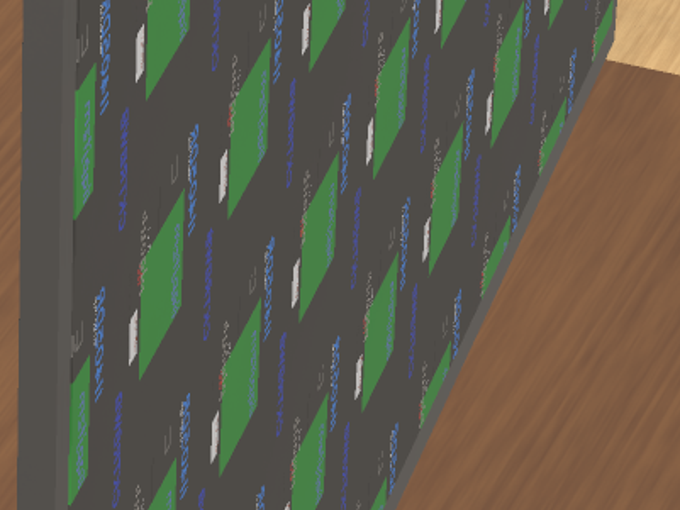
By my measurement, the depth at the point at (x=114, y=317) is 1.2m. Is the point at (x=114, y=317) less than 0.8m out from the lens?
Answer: No
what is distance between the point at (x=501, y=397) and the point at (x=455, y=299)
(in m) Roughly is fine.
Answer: 0.2
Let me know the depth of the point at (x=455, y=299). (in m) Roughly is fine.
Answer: 1.6
